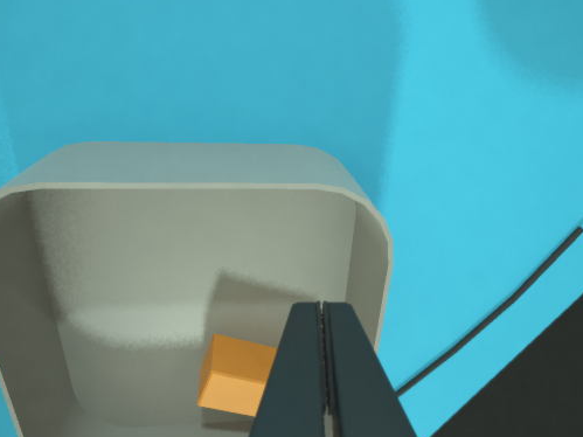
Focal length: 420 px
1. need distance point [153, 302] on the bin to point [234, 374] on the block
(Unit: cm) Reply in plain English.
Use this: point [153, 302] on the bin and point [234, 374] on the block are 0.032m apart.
It's 3.2 centimetres, as stated.
